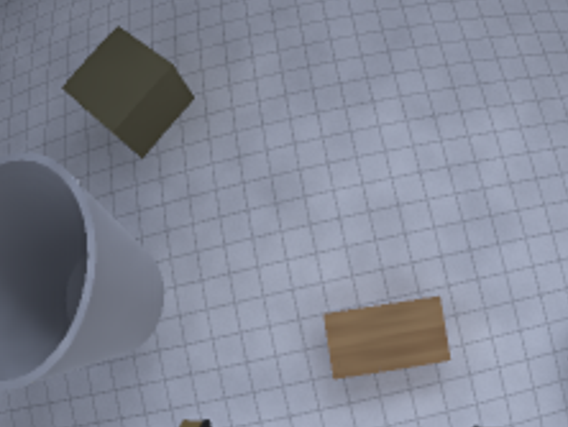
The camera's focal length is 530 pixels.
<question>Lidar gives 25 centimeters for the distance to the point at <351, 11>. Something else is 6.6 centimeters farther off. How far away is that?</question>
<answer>31.6 centimeters</answer>
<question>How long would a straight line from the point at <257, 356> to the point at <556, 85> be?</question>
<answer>18.6 centimeters</answer>
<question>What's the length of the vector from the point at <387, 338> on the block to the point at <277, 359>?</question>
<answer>4.8 centimeters</answer>
